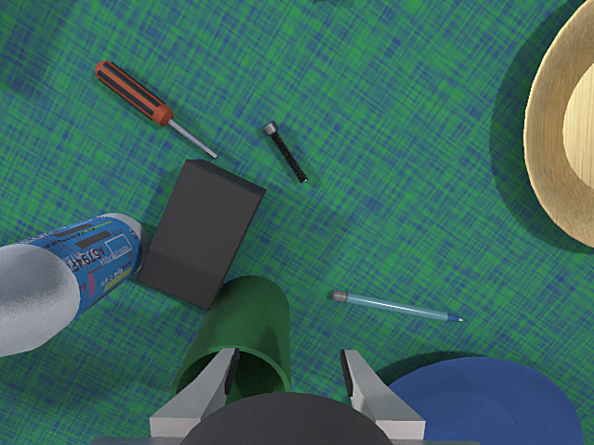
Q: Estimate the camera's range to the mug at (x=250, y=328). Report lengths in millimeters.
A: About 191 mm
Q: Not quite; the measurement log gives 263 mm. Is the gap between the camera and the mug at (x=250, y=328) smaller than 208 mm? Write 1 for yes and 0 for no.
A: 0
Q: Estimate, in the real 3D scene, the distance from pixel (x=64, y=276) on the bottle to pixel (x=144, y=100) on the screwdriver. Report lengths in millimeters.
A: About 182 mm
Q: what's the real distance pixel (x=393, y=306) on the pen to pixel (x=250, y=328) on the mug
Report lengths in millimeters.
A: About 192 mm
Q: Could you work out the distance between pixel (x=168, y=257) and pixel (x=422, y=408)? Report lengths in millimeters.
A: About 374 mm
